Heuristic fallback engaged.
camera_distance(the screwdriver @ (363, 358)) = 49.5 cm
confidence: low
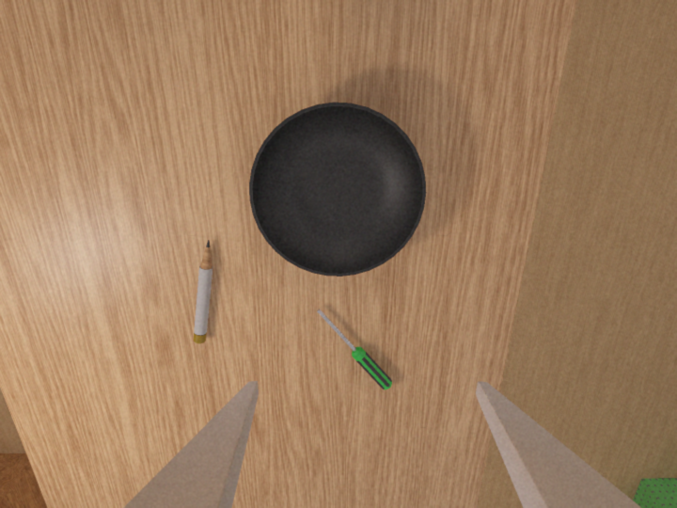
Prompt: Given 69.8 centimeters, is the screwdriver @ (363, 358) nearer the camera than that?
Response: yes

